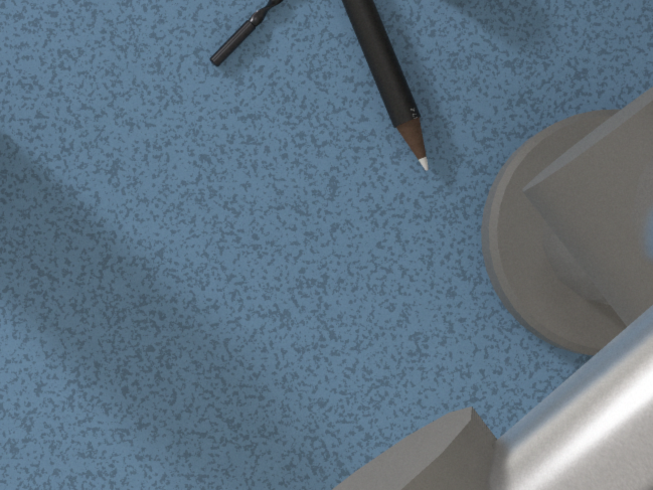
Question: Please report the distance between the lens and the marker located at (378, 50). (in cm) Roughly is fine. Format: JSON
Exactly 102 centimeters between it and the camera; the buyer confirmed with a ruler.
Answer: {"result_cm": 102}

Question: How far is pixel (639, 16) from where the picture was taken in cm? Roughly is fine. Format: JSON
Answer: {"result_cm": 105}

